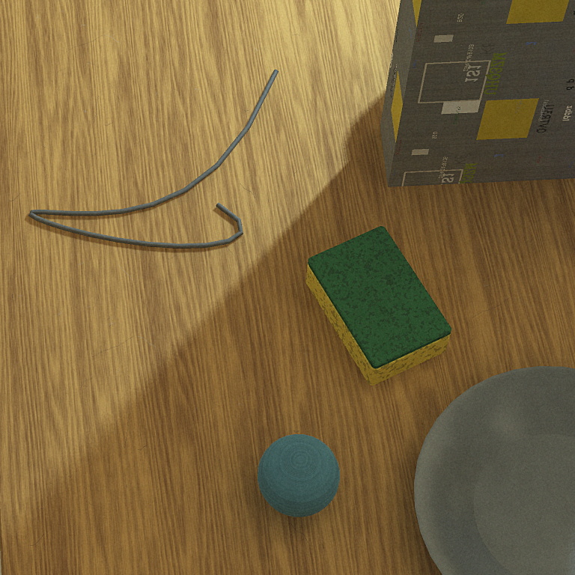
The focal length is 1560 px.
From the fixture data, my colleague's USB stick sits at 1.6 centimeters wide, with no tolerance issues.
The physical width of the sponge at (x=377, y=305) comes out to 7.2 centimeters.
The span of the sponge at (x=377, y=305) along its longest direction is 10.5 centimeters.
